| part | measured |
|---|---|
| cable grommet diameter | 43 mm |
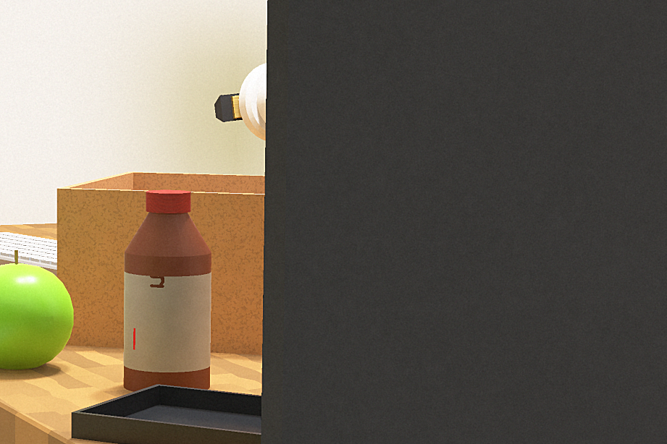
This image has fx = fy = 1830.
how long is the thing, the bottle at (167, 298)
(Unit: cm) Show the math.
Depth ≈ 120.1 cm
Opposite edges: (167, 190), (167, 385)
Span in the image = 385 − 190 = 195 px
Actual span = depth × span in the image ÷ focal length = 120.1 × 195 ÷ 1830 = 12.8 cm
